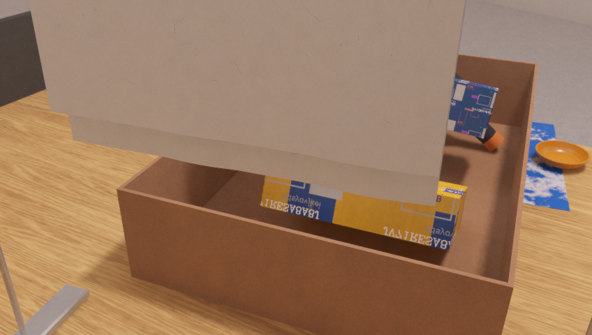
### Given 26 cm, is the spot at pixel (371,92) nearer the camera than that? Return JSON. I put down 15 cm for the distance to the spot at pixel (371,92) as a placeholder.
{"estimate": false}

